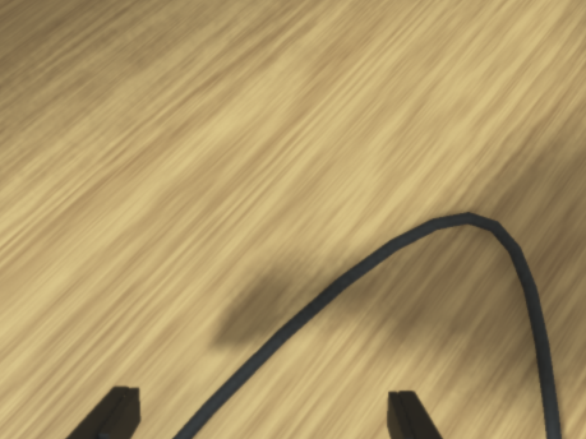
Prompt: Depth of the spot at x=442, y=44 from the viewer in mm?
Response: 207 mm

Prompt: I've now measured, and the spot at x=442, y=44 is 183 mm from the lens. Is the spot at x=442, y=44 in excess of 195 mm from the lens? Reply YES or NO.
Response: NO

